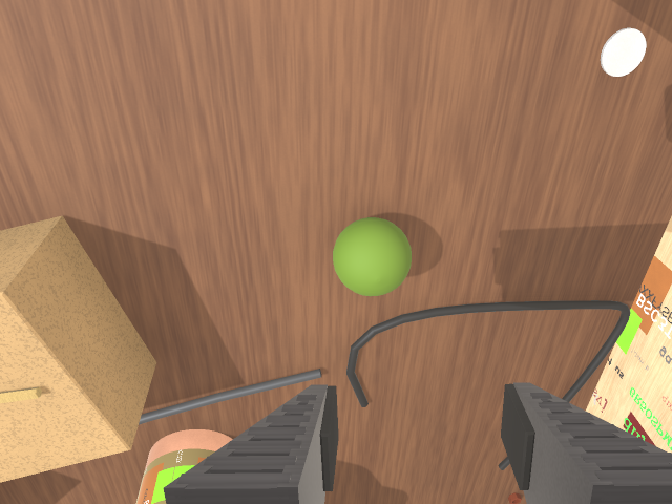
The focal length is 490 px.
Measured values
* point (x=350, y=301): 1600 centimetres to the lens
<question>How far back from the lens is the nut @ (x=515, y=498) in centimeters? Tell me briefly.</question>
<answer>The depth is 41.9 centimetres.</answer>
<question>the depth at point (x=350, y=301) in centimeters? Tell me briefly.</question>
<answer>That 1600 centimetres doesn't fit this picture. I'd estimate 28.7 centimetres.</answer>
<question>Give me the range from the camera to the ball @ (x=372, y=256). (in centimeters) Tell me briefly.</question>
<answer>That's 22.7 centimetres.</answer>
